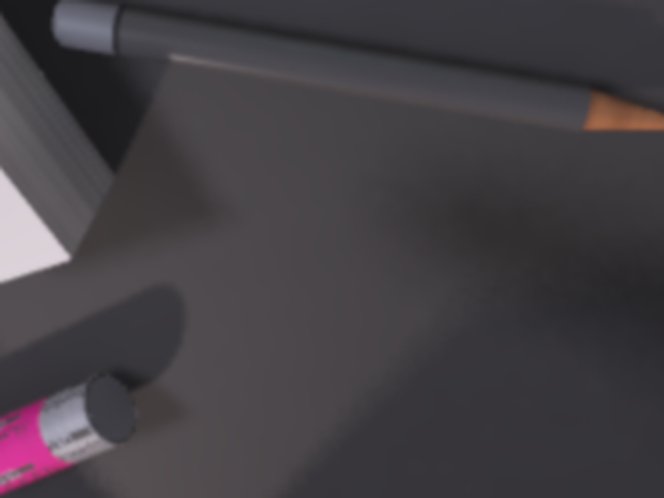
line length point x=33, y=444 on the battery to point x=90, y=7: 92mm
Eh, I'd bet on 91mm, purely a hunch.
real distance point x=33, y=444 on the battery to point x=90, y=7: 92mm
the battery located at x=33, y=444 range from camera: 196mm
